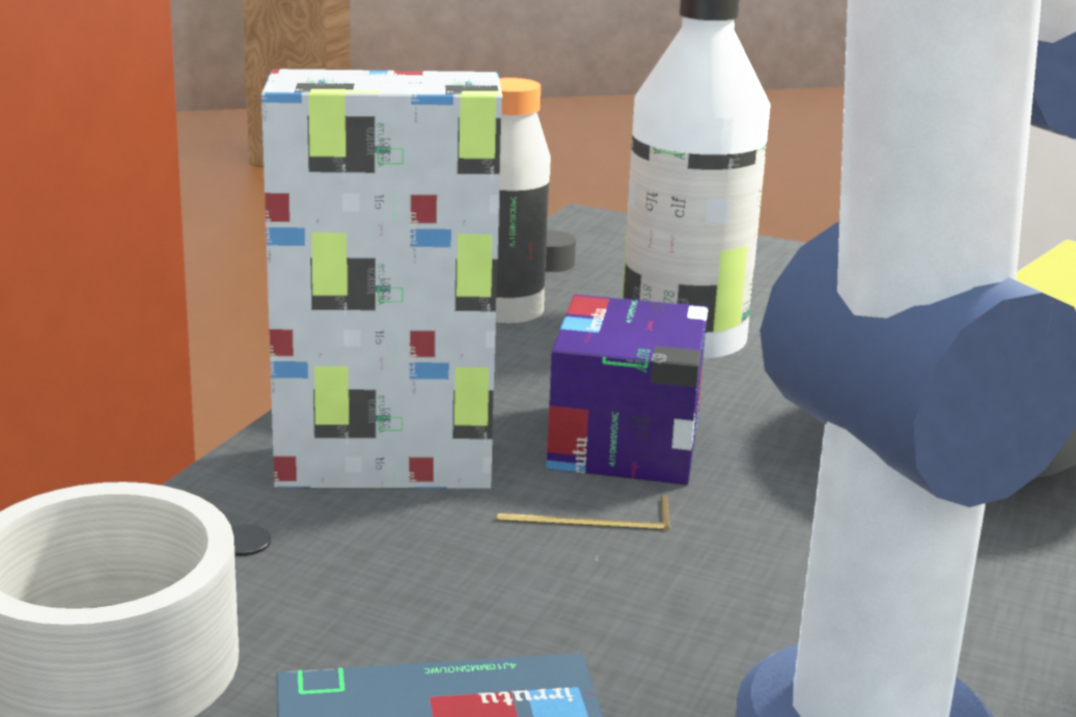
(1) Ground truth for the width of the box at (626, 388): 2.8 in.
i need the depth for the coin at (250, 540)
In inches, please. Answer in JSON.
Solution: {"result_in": 26.1}
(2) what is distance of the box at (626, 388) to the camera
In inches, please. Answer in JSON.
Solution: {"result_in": 28}
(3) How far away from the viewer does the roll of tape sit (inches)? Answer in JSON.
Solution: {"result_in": 20.5}
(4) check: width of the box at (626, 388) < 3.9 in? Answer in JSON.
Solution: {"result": true}
